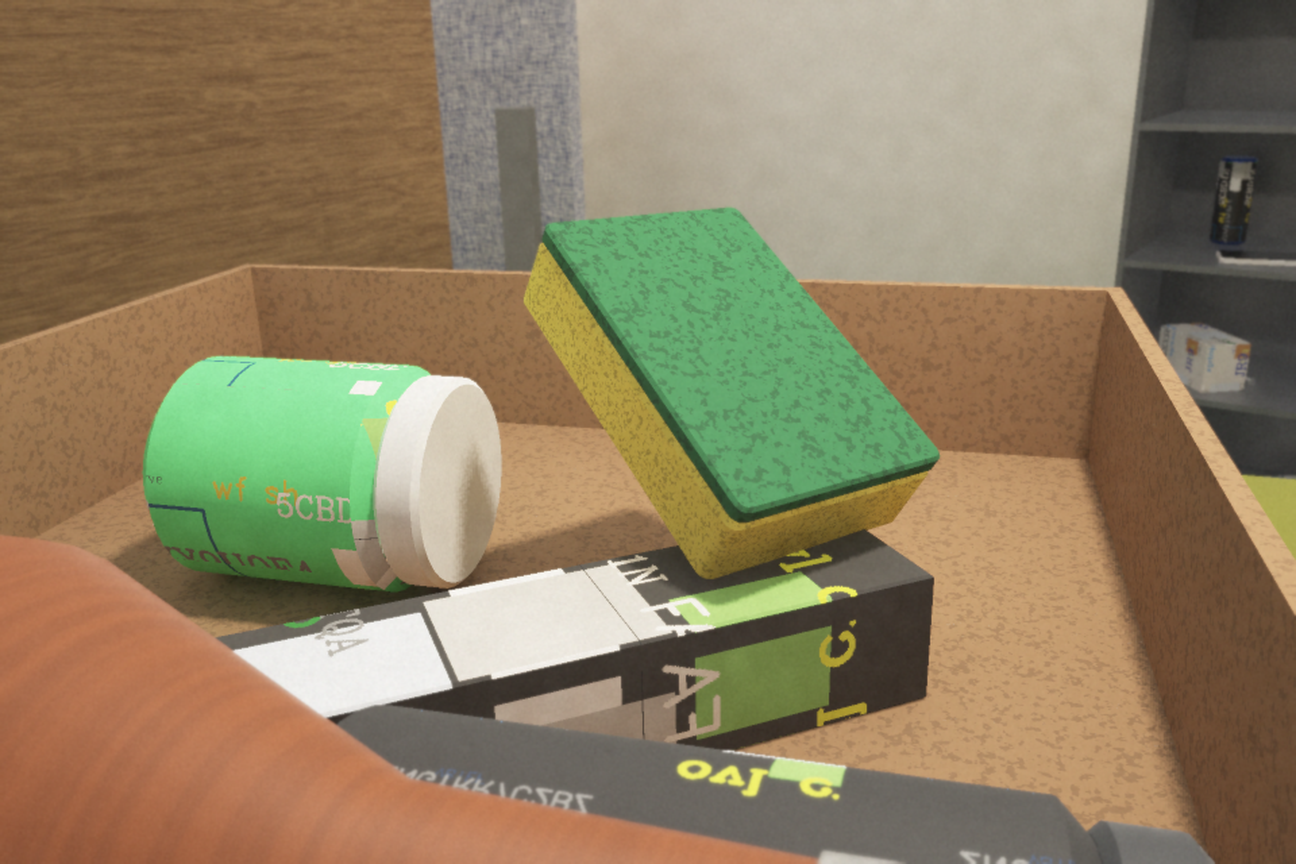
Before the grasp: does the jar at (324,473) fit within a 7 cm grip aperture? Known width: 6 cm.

yes

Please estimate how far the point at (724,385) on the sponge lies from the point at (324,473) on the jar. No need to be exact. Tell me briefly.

11 cm

